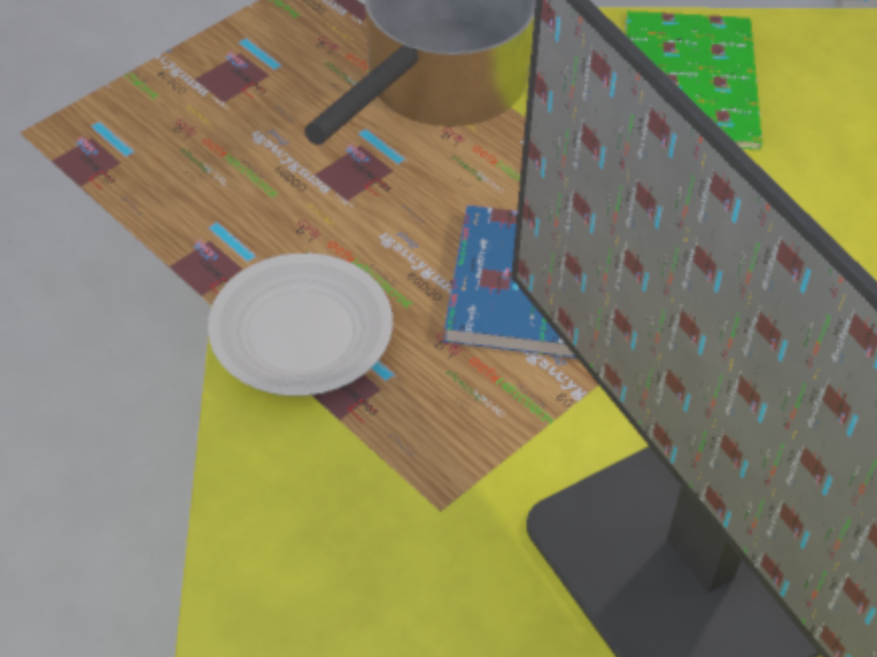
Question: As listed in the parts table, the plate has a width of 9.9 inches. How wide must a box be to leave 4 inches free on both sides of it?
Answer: 17.9 inches

